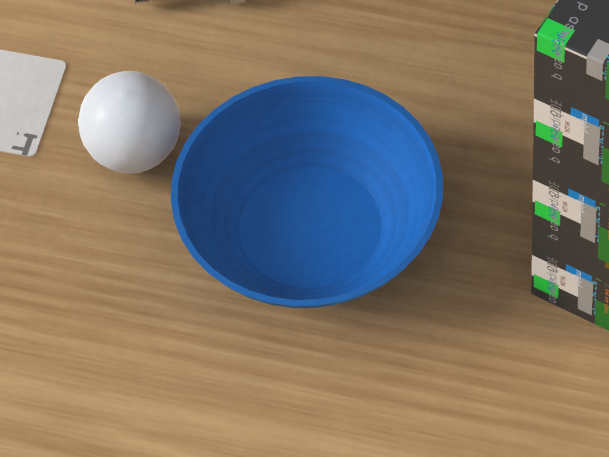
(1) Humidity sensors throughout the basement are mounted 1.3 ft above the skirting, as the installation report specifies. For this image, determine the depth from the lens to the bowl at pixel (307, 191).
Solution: 4.7 ft
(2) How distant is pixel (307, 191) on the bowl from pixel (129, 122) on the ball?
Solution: 0.3 ft
